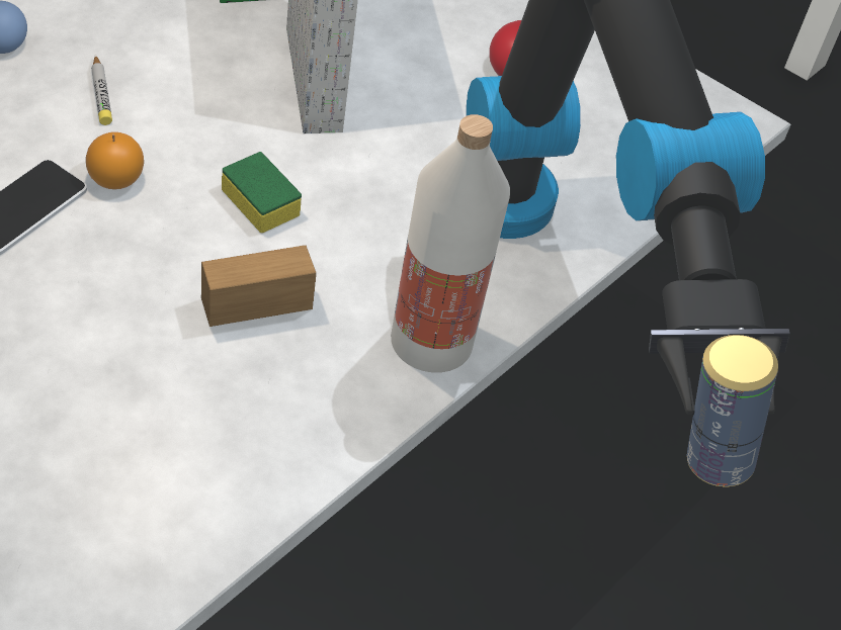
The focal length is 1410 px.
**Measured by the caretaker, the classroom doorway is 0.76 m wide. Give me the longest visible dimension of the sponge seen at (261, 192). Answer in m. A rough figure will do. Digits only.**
0.09

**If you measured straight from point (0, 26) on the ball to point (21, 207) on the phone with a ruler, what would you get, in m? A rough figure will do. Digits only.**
0.28

